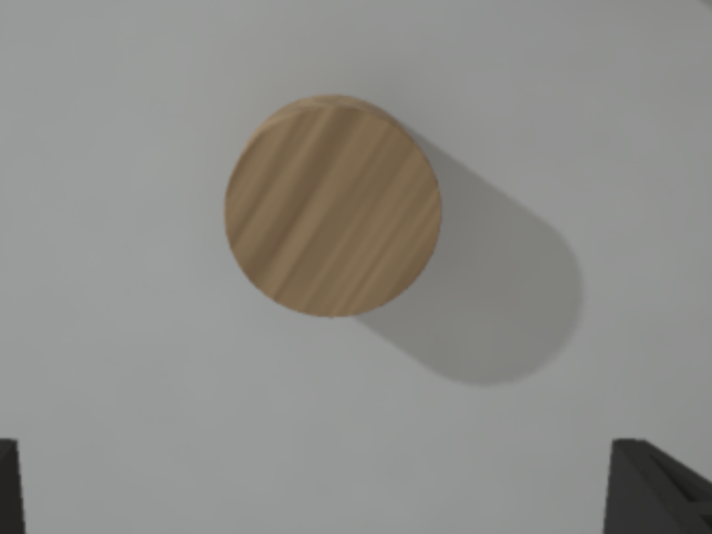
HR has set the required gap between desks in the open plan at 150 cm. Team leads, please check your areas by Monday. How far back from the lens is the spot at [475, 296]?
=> 21.5 cm
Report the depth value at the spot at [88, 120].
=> 19.4 cm
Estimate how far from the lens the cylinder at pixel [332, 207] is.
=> 17.8 cm
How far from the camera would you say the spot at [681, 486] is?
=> 10.1 cm
